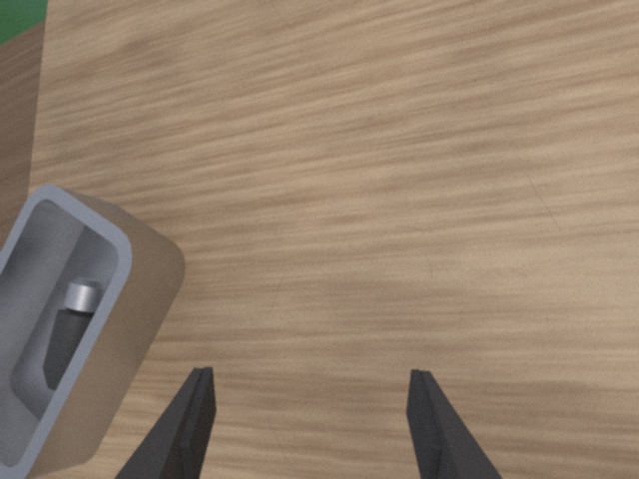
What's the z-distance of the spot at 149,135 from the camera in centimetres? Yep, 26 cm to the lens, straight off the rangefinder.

26 cm

